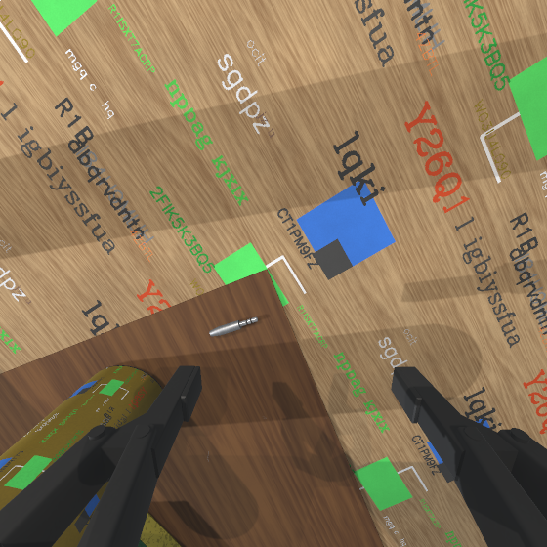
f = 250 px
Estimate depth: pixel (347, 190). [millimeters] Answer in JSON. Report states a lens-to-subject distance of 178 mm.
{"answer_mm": 178}

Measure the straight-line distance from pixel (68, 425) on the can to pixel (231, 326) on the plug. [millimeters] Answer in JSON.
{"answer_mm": 112}

